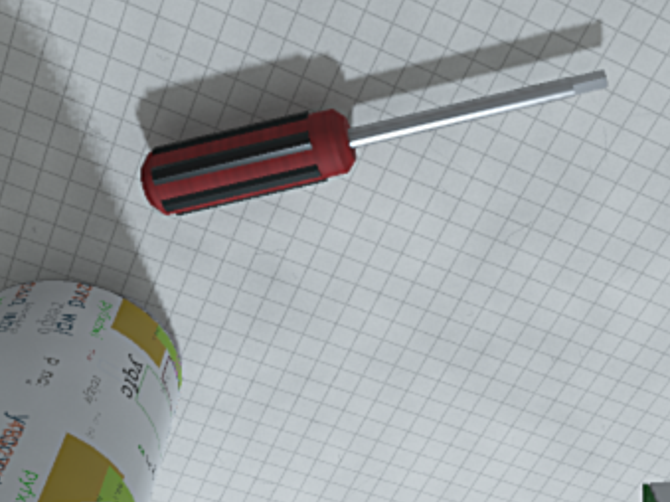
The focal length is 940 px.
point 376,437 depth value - 0.354m
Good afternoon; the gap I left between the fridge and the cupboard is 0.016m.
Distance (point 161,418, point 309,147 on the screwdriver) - 0.101m
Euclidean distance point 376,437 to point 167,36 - 0.165m
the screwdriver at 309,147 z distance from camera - 0.272m
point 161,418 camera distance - 0.306m
